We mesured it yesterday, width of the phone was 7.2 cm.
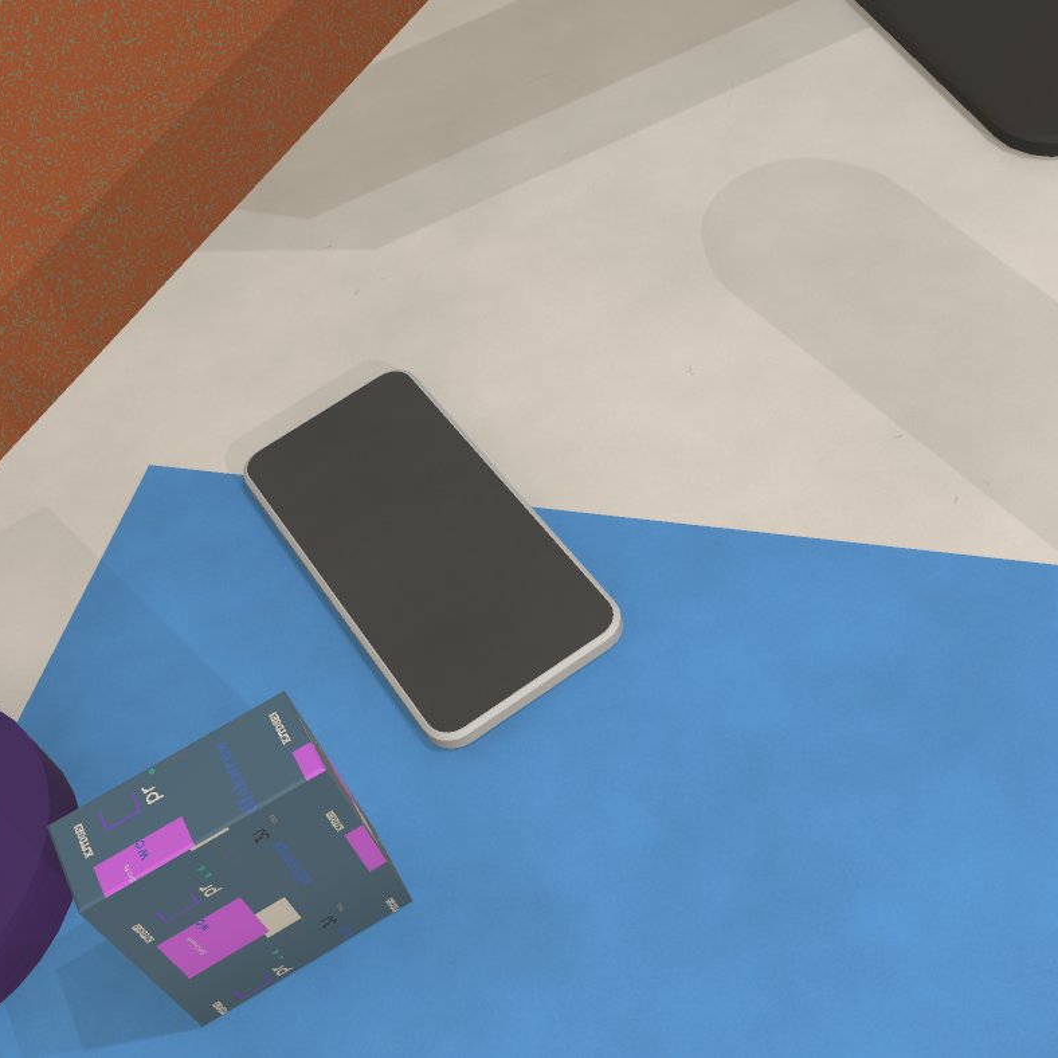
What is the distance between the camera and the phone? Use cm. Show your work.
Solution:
True span ≈ 7.2 cm, as given
Edges: (342, 615), (516, 490)
Span in pixels = √((516 - 342)² + (615 - 490)²) = 214 px
Focal length ≈ 1590 px
Distance = focal length · true span / span in pixels = 1590 · 7.2 / 214 = 53.5 cm
